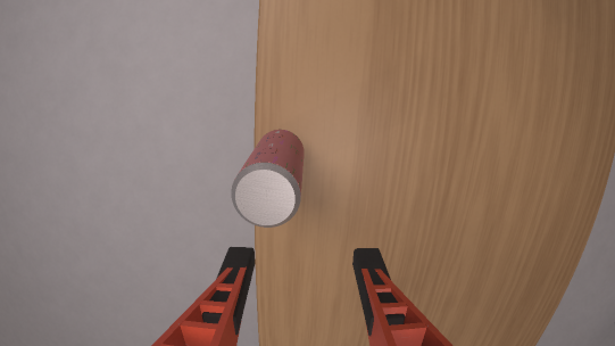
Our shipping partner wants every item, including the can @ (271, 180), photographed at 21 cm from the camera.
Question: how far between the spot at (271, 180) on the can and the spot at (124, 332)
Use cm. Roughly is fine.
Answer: 158

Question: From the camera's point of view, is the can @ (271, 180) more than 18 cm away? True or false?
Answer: True

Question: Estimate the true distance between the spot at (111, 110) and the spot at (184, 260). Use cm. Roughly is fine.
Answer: 60

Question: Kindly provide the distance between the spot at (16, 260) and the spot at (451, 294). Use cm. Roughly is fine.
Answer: 194

